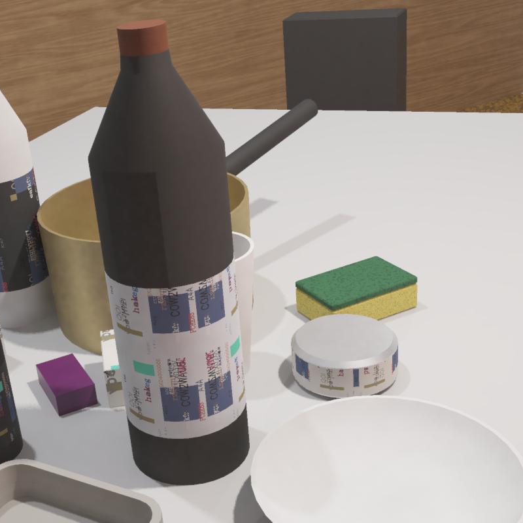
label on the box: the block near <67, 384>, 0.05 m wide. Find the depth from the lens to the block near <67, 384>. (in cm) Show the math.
Physical size = 5.0 cm (your figure)
Edge pixels: (44, 391), (89, 376)
Size in pixels = sqrt((89 - 44)^2 + (391 - 376)^2) = 47 px
Focal length ≈ 860 px
Depth = focal length * physical size / size in pixels = 860 * 5.0 / 47 = 91.5 cm
